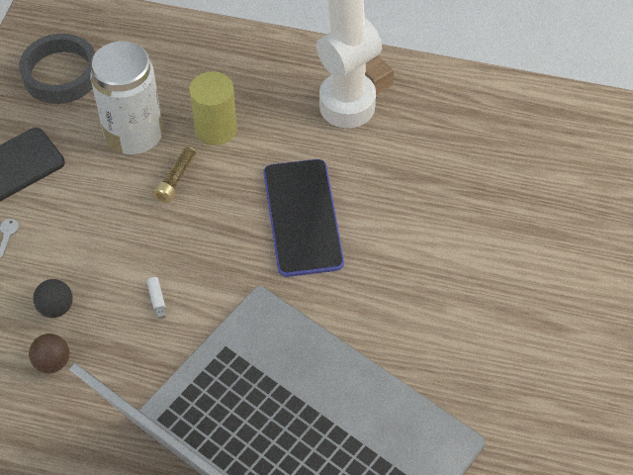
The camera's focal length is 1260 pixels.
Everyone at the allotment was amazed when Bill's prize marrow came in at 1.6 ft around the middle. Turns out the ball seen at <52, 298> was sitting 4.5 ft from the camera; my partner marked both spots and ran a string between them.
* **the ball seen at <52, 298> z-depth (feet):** 4.5
